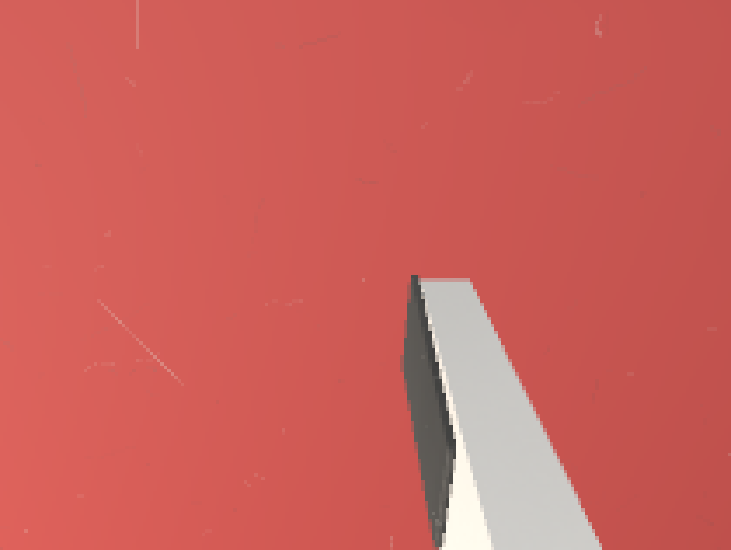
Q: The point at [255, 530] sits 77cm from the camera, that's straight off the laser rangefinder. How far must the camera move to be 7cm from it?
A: 70cm
